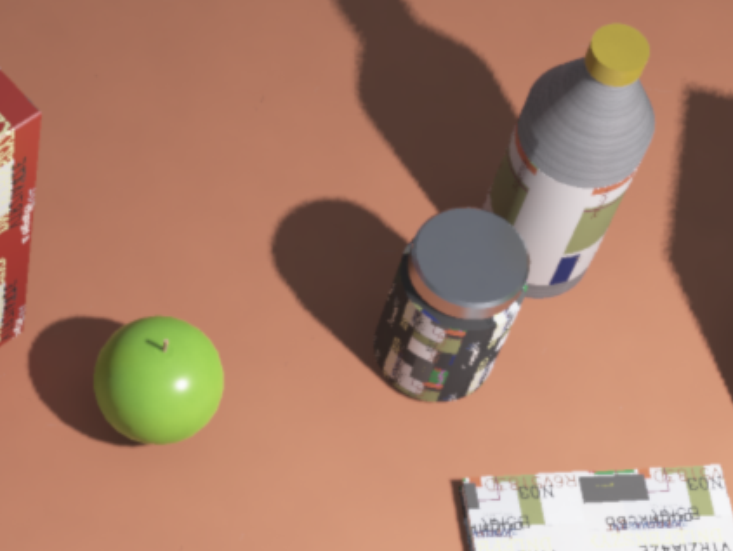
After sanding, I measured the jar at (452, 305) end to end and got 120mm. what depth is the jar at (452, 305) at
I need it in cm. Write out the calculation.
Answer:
Real size: about 12.0 cm (as stated)
Endpoints: (419, 399), (486, 210)
Apparent size = sqrt((486 - 419)^2 + (399 - 210)^2) = 201 px
Focal length: about 2280 px
Depth = focal length * real size / apparent size = 2280 * 12.0 / 201 = 136.1 cm
